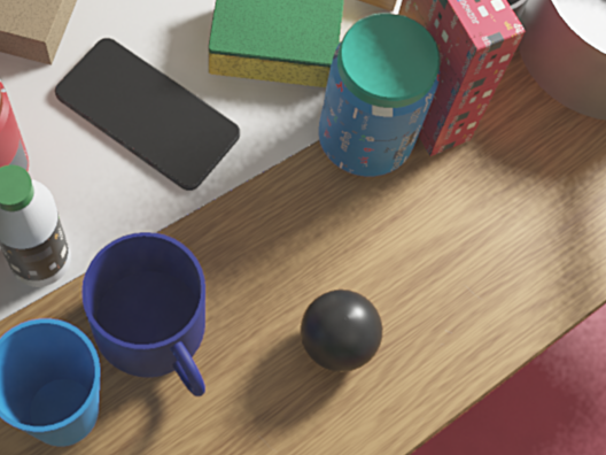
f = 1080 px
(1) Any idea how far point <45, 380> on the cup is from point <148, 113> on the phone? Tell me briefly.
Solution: approx 9.7 in
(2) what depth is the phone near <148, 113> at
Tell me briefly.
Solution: 36 in, roughly.
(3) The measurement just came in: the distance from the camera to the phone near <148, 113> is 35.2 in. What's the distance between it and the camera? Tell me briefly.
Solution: 35.2 in.
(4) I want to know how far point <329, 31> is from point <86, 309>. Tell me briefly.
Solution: Straight line: 12.5 in.
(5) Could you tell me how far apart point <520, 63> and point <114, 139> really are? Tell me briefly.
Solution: 14.1 in
